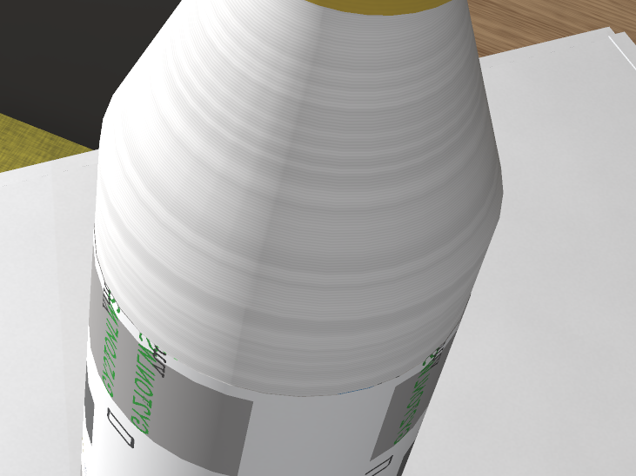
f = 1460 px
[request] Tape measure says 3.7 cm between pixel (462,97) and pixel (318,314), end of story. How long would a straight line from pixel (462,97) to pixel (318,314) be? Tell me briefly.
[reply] A string stretched from pixel (462,97) to pixel (318,314) would measure 3.7 cm.
